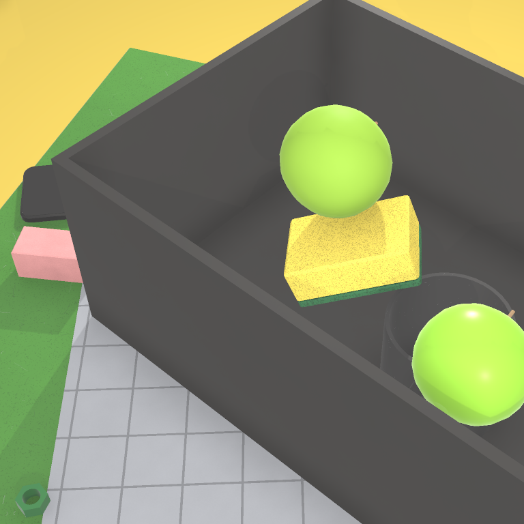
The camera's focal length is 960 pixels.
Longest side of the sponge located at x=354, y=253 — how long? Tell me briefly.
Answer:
10.1cm end to end.
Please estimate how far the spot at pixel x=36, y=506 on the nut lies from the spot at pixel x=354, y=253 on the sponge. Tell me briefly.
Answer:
Somewhere around 27.9cm.
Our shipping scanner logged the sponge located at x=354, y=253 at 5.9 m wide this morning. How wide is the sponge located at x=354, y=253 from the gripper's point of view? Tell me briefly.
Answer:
5.9 m can't be right. It looks like about 5.9cm.
